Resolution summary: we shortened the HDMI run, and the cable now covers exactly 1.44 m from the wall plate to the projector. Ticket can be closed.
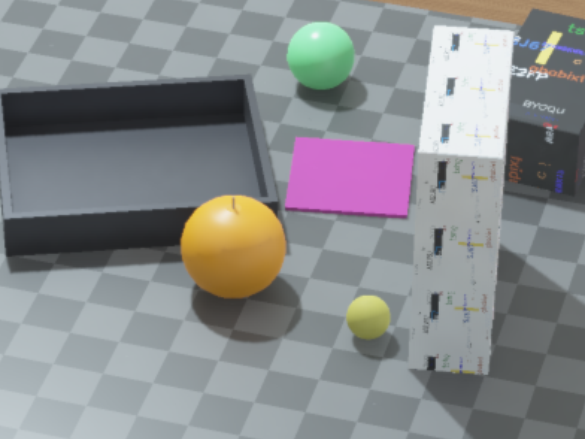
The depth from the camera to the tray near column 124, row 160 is 2.6 m.
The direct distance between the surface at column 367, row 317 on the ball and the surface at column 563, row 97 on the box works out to 0.3 m.
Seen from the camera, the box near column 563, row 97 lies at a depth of 2.58 m.
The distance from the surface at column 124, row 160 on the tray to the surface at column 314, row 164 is 0.15 m.
